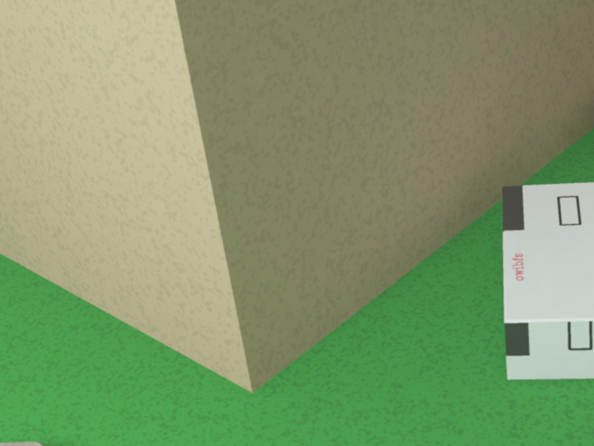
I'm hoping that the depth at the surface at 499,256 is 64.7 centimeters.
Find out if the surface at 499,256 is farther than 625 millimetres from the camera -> no
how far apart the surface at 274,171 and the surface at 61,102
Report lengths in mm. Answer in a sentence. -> The vector from the surface at 274,171 to the surface at 61,102 has a length of 93 millimetres.
